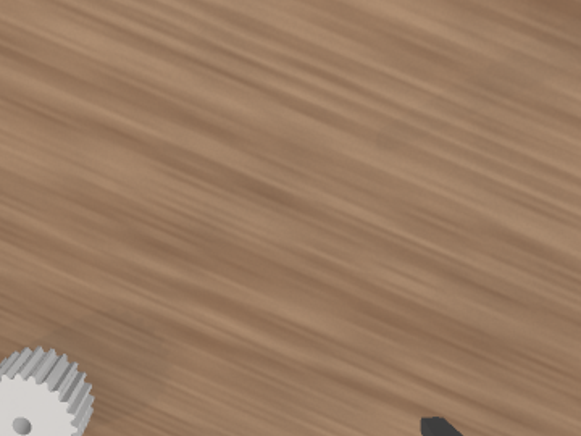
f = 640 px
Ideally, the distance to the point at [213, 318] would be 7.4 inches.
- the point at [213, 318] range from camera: 7.7 inches
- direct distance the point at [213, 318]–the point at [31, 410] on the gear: 2.3 inches
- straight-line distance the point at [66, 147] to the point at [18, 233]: 1.2 inches
